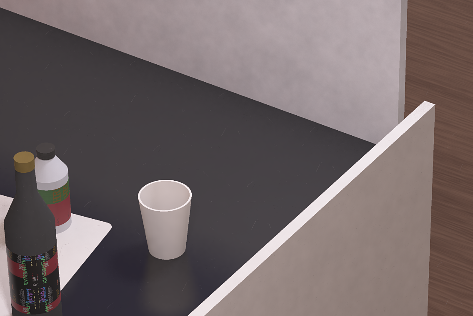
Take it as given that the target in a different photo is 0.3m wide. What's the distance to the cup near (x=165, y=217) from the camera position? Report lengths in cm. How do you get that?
Physical span ≈ 7.1 cm
Endpoints: (142, 219), (188, 219)
Span in pixels = 188 - 142 = 46 px
Focal length ≈ 2340 px
Depth = focal length × physical span / span in pixels = 2340 × 7.1 / 46 = 361.2 cm
